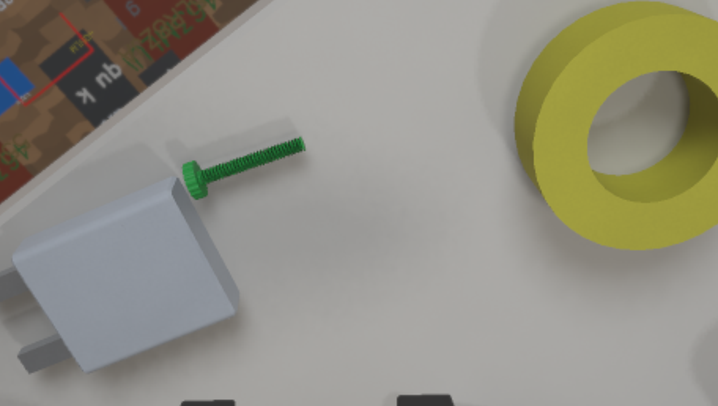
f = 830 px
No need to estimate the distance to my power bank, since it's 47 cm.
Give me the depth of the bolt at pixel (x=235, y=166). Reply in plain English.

The depth of the bolt at pixel (x=235, y=166) is 20.3 cm.

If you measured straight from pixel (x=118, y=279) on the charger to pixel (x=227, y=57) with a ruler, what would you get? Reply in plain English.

Measured in 3D, the distance from pixel (x=118, y=279) on the charger to pixel (x=227, y=57) is 6.1 cm.

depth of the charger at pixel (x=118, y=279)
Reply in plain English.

Seen from the camera, the charger at pixel (x=118, y=279) lies at a depth of 20.5 cm.

